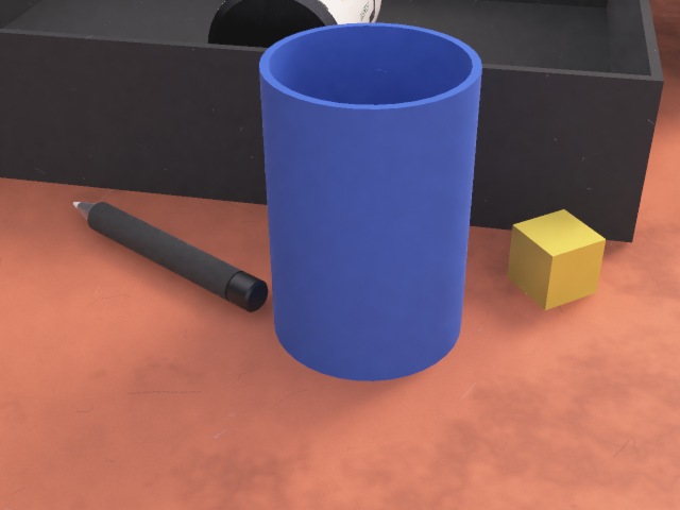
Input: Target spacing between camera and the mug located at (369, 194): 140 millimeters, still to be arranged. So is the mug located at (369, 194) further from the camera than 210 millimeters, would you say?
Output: yes
